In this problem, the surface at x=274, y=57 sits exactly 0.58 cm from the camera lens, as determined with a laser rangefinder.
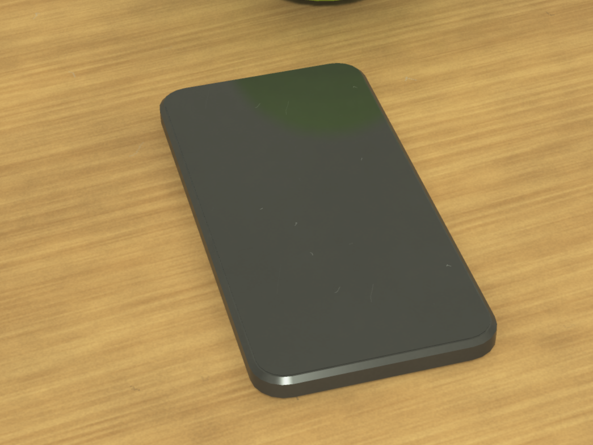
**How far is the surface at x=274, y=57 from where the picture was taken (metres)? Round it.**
Roughly 0.58 metres. The 0.58 cm figure must have the wrong number or unit.

